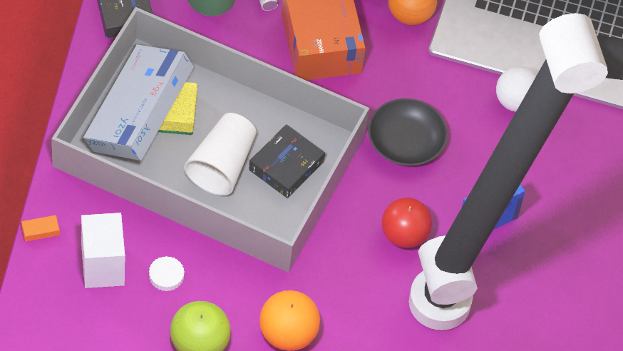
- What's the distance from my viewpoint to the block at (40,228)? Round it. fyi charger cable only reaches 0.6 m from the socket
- 3.6 m
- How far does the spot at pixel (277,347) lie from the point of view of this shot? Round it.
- 3.5 m
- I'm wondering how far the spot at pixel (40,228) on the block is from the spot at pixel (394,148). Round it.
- 0.5 m
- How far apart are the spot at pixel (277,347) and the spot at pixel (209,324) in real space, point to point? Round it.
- 0.1 m
